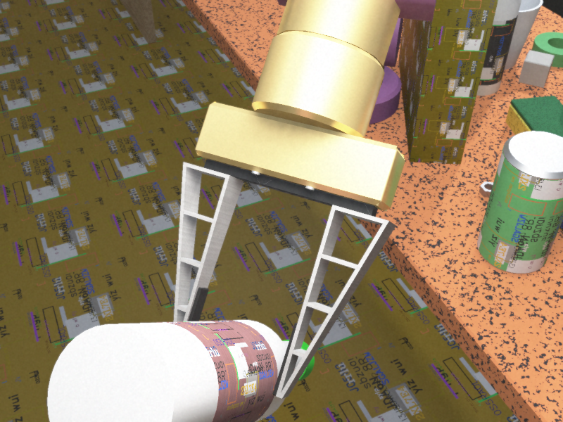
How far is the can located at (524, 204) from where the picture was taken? 22 inches
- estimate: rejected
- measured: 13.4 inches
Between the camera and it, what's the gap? 13.4 inches
